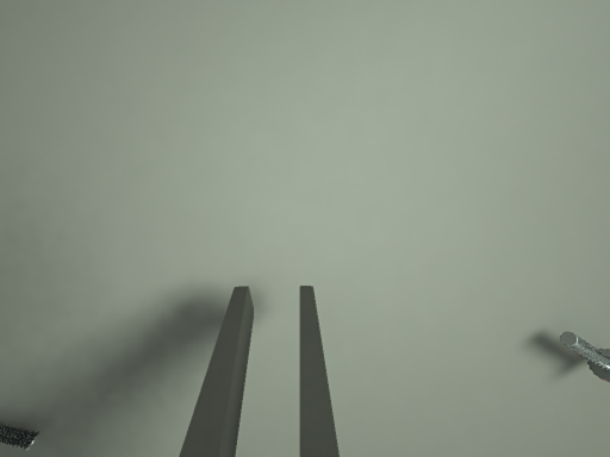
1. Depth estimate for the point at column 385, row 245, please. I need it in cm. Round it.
about 12 centimetres
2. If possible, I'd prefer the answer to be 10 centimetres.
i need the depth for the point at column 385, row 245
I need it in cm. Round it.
about 12 centimetres
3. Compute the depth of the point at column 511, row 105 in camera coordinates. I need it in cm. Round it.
about 10 centimetres
